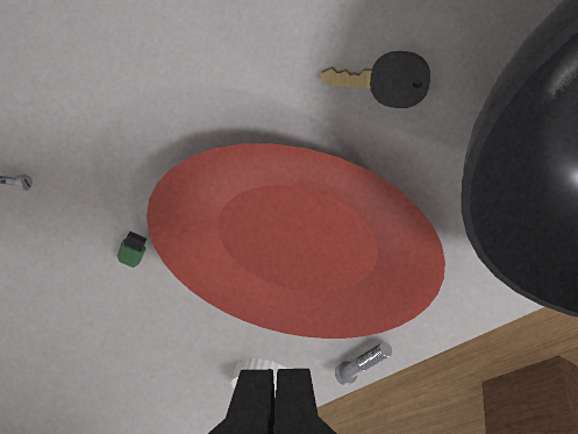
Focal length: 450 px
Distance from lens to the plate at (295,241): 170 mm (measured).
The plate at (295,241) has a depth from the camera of 170 mm.
